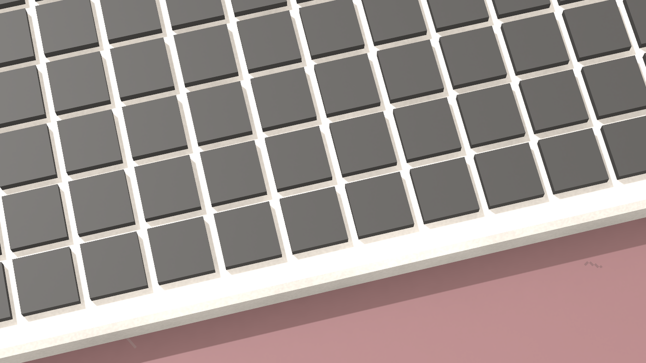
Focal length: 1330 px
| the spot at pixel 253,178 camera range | 37.8 cm |
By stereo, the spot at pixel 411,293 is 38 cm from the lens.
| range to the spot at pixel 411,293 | 38 cm |
